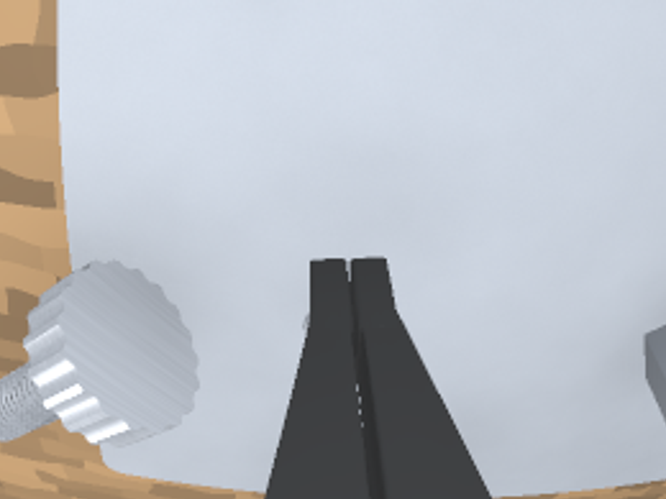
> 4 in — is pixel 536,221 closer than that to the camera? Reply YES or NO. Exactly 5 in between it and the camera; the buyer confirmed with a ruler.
NO
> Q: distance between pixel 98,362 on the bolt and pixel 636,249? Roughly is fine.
5 in
